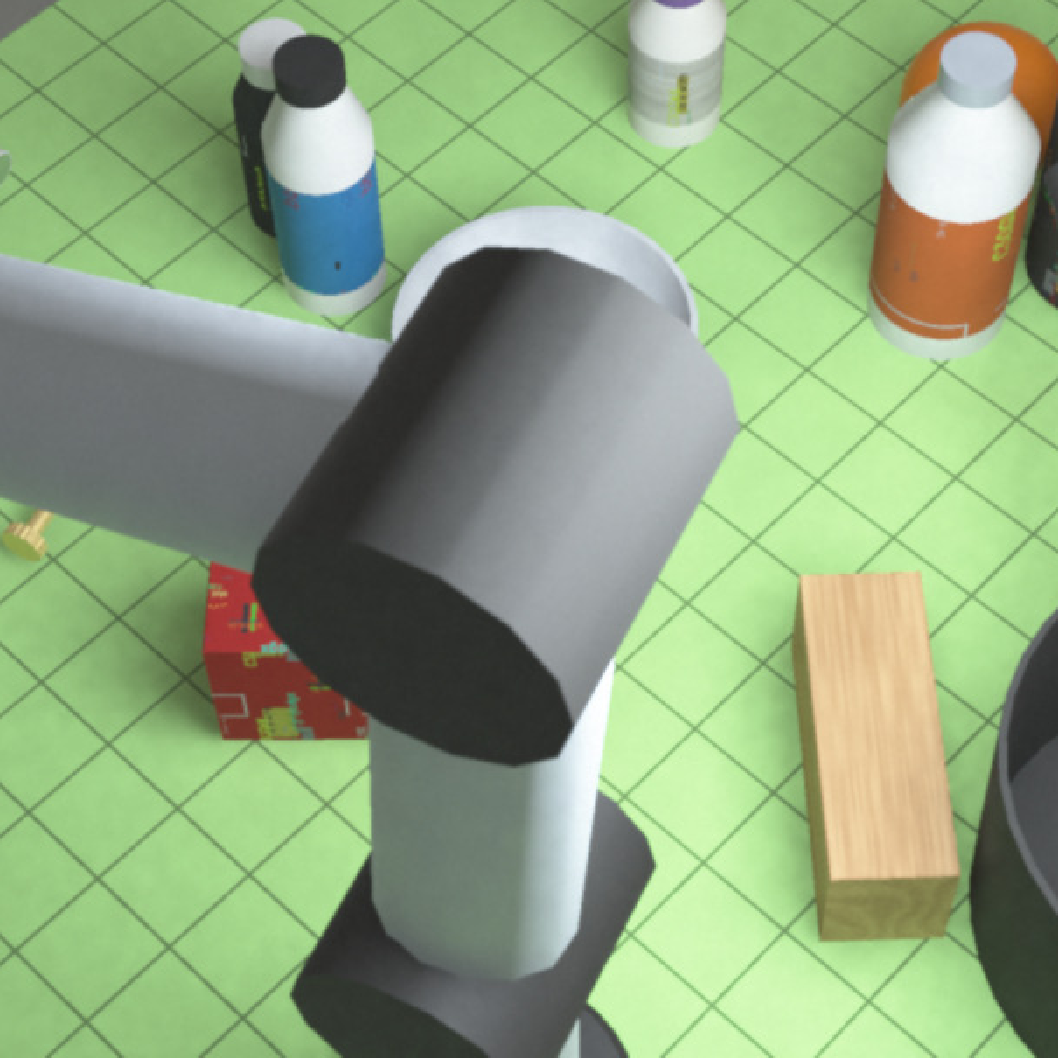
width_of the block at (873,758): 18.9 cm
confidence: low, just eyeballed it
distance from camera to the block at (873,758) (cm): 101
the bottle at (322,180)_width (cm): 4.5
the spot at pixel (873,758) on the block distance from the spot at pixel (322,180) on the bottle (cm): 33.7
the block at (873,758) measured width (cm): 5.4
